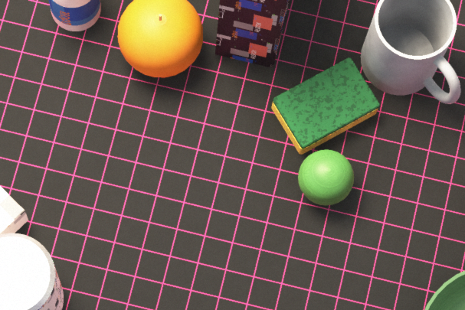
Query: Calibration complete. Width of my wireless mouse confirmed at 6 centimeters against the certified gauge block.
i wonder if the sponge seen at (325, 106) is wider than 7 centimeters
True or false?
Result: False
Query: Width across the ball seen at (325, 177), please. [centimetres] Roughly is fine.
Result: The width across the ball seen at (325, 177) works out to 5 centimeters.
